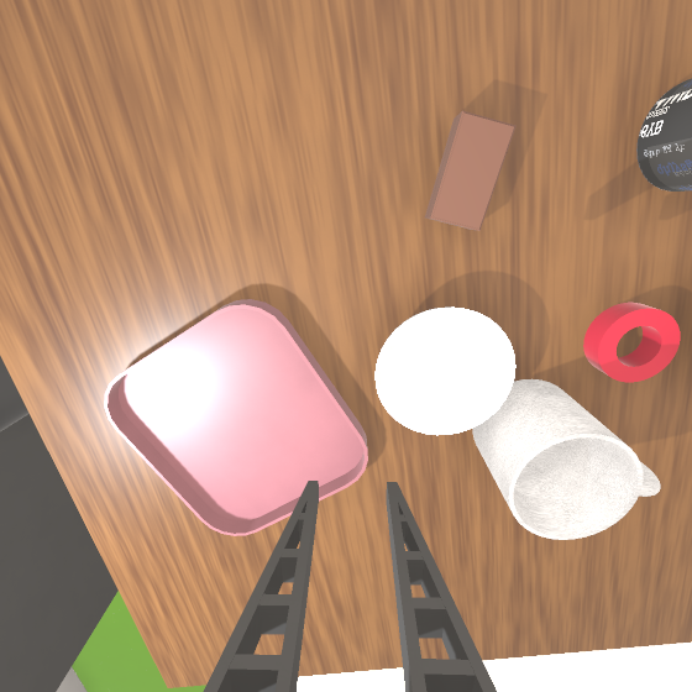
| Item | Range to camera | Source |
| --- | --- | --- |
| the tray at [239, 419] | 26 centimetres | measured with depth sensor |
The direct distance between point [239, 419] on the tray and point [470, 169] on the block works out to 21 centimetres.
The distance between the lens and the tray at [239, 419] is 26 centimetres.
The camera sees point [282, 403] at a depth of 26 centimetres.
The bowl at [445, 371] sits 24 centimetres from the camera.
